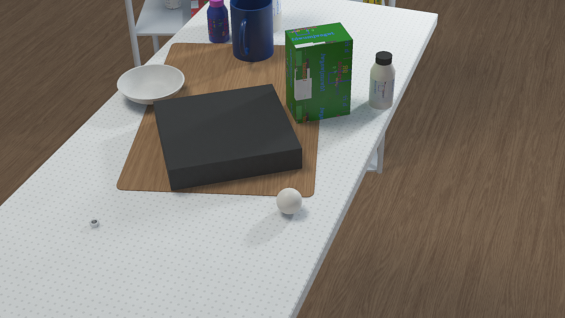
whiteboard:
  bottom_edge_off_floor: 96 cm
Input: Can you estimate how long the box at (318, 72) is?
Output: 16.5 cm
